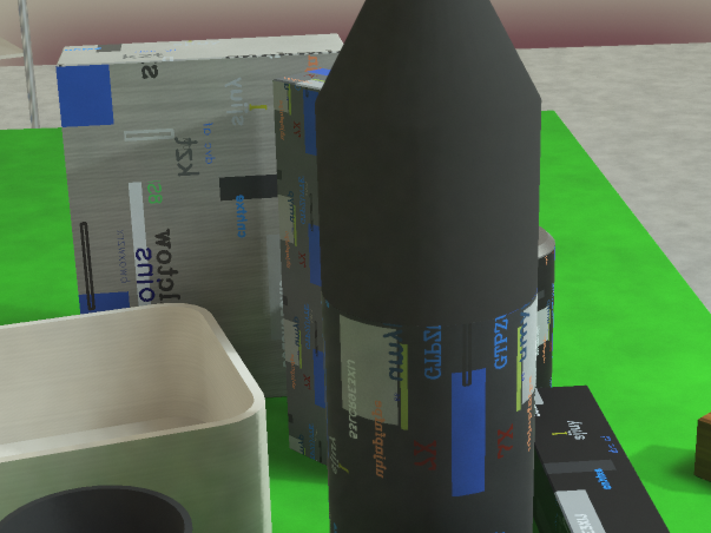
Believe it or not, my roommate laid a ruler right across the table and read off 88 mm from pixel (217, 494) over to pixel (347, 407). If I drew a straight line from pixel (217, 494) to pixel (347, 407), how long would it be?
88 mm.
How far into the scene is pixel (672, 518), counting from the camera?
495 mm.
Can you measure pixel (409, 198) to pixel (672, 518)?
197 mm.
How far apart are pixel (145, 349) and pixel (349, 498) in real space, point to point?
181 mm.
